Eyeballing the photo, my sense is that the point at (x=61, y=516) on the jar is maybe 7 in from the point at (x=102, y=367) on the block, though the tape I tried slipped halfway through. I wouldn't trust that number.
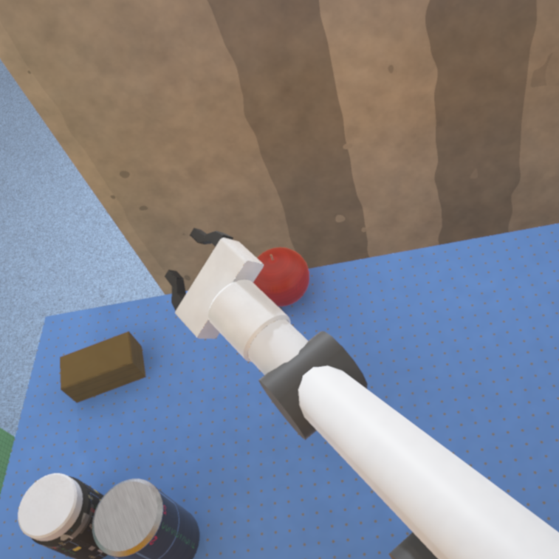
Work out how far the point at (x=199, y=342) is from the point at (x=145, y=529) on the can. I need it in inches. roughly 11.7 in
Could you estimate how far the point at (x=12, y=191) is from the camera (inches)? roughly 91 in
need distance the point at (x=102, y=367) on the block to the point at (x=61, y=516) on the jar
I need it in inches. roughly 8.7 in
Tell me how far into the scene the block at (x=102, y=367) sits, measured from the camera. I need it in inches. roughly 30.3 in
